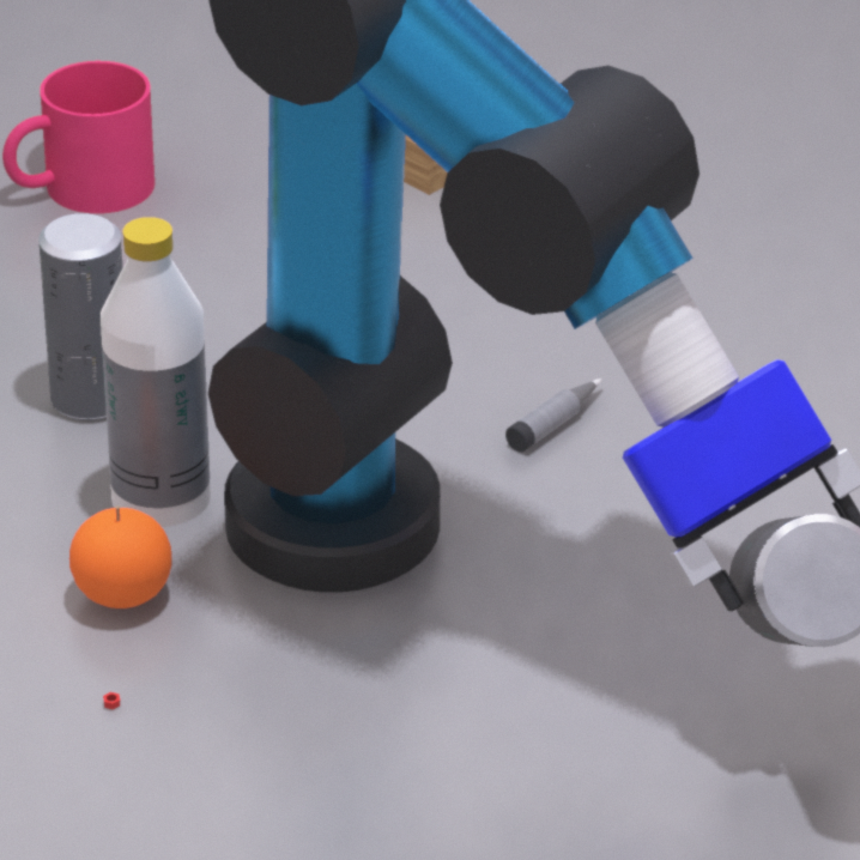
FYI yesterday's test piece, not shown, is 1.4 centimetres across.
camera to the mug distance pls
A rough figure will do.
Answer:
Roughly 239 centimetres from the viewpoint.
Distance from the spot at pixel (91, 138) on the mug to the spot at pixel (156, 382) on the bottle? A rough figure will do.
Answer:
They're about 38 centimetres apart.
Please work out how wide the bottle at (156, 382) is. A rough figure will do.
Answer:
6 centimetres
